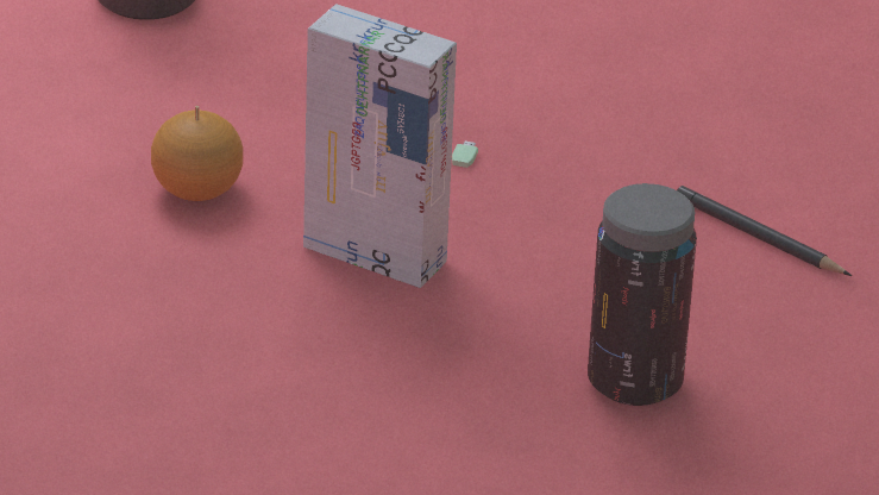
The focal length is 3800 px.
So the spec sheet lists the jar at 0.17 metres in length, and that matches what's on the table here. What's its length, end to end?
0.17 metres
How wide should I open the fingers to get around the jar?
0.07 metres
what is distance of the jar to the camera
2.79 metres
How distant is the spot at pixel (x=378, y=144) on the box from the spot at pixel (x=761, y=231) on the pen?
0.33 metres
